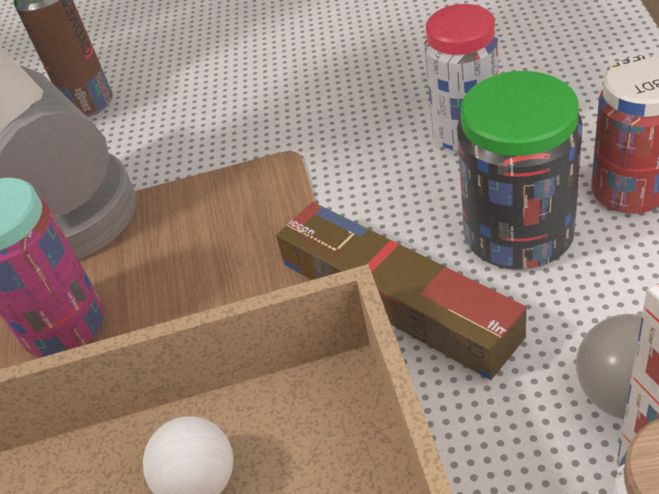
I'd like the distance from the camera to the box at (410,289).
591 millimetres, roughly.
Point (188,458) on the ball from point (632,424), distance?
About 261 millimetres, straight-line.
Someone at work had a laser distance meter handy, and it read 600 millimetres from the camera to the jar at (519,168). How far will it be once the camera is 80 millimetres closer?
It works out to 520 millimetres.
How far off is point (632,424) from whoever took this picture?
That's 510 millimetres.
